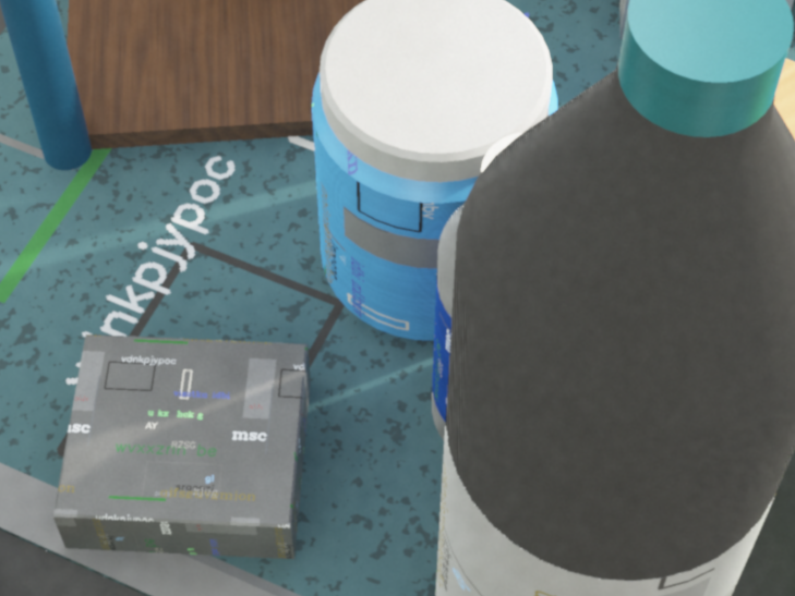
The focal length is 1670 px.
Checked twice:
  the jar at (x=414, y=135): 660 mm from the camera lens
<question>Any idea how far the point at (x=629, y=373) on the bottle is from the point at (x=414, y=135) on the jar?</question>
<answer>259 mm</answer>
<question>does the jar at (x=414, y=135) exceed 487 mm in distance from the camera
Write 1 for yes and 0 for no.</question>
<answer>1</answer>
